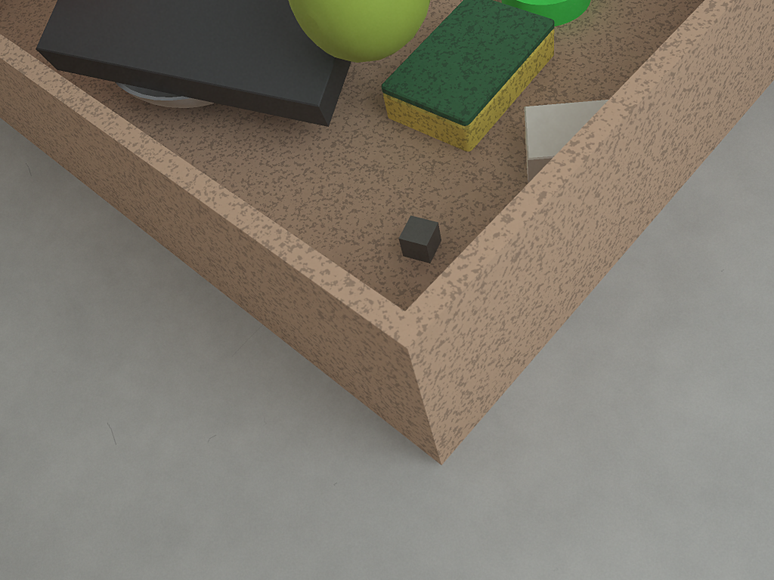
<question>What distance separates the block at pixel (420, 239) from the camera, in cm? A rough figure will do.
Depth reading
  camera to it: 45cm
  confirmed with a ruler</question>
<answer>45cm.</answer>
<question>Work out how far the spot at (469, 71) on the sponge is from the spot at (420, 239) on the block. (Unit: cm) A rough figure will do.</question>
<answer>13cm.</answer>
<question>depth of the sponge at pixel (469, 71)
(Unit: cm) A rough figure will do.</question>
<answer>50cm.</answer>
